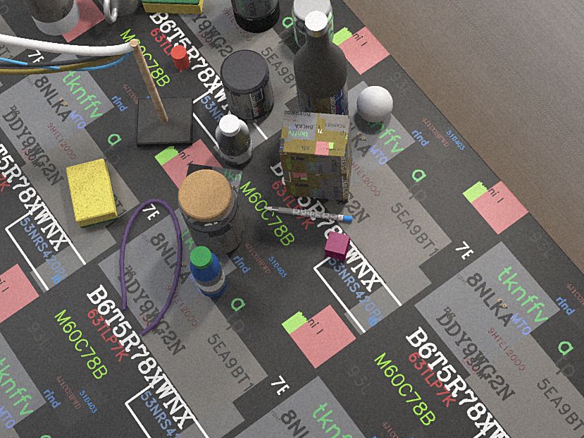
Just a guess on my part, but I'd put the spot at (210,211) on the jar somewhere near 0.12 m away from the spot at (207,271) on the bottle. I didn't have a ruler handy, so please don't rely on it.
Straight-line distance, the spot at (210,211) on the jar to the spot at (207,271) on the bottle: 0.09 m.
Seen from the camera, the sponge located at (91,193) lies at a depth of 1.71 m.
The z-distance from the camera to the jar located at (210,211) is 1.55 m.
